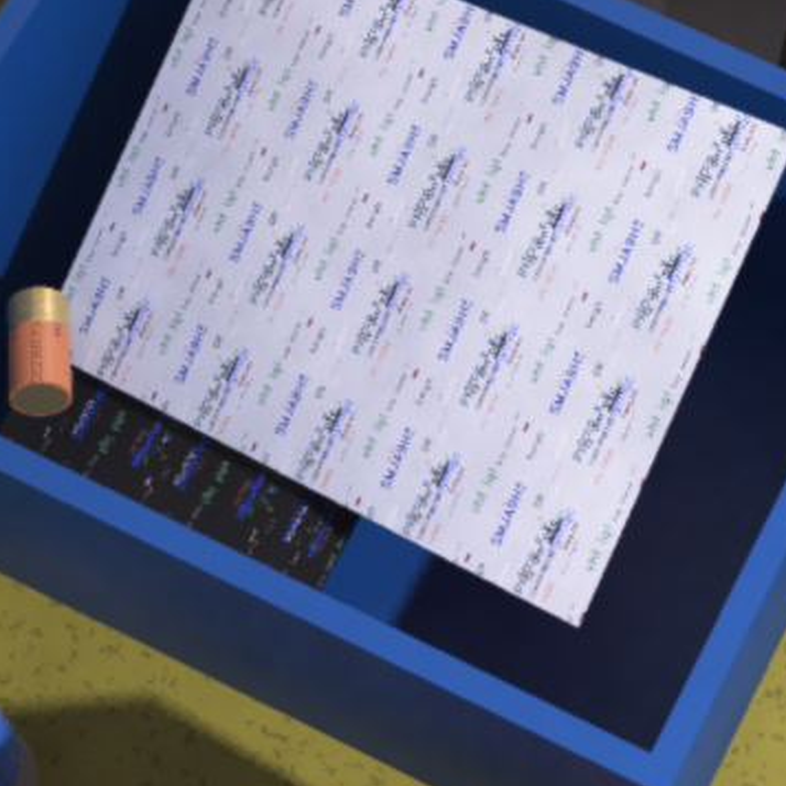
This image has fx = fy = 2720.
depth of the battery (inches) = 45
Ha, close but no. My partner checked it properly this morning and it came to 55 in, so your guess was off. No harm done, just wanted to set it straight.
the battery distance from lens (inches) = 55
